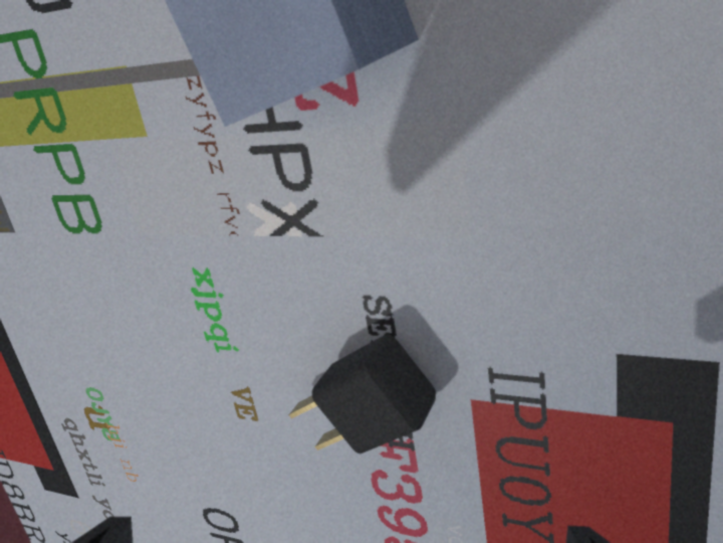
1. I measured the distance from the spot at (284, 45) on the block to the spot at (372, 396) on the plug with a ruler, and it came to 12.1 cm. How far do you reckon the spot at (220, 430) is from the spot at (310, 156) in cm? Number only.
15
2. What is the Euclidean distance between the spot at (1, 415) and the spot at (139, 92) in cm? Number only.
24.2
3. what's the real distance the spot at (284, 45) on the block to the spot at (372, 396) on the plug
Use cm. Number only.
12.1
